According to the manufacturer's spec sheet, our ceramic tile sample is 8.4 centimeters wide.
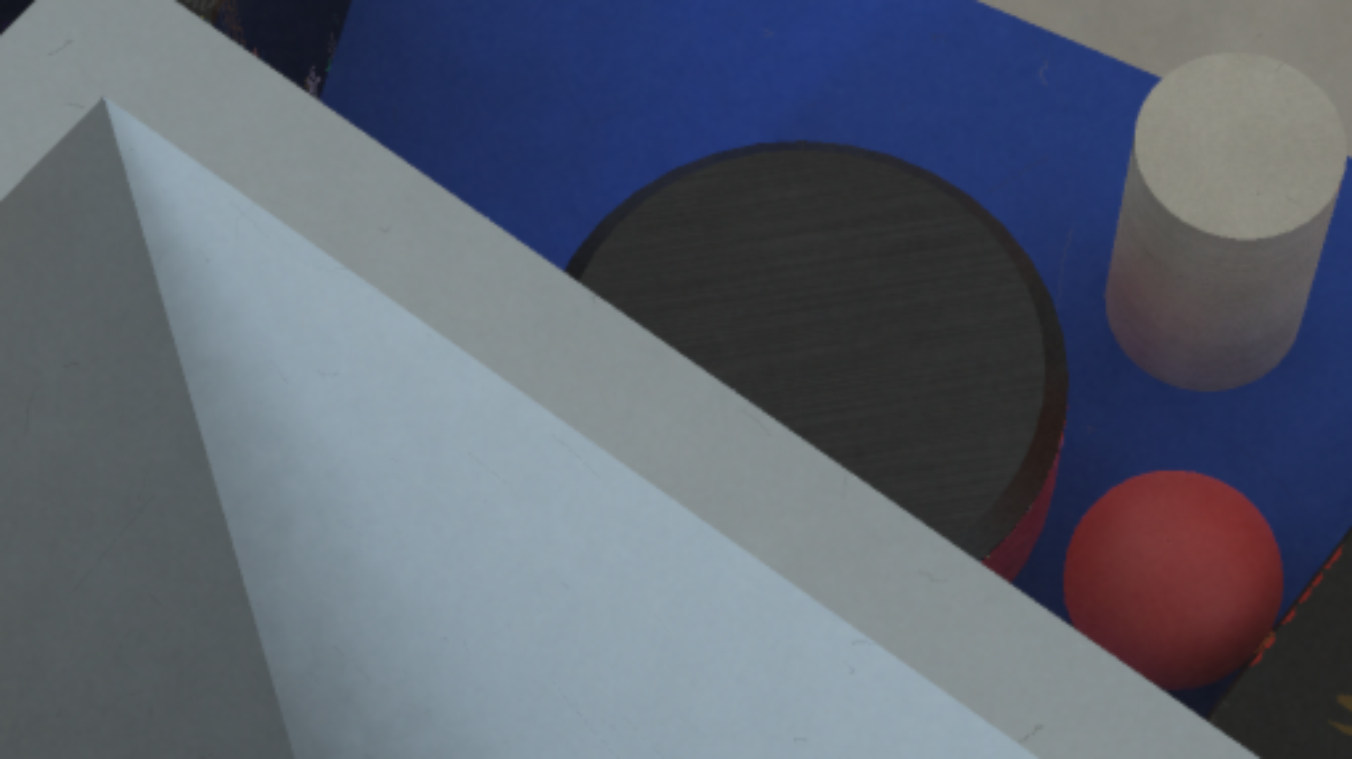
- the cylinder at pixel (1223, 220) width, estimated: 3.2 centimeters
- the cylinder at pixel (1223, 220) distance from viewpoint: 61.9 centimeters
